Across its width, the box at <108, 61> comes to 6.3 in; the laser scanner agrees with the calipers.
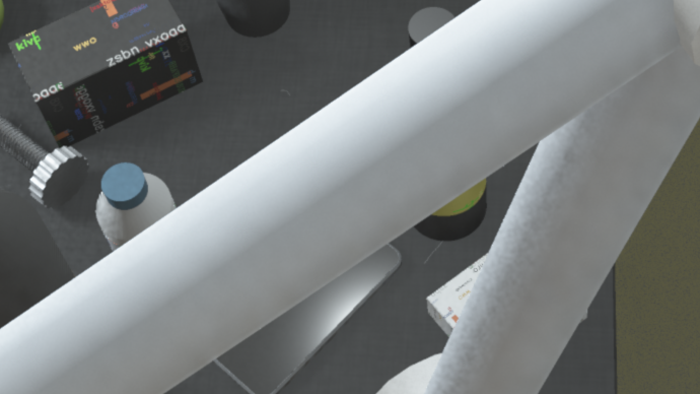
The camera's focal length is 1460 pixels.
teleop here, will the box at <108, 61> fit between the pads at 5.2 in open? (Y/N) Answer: N
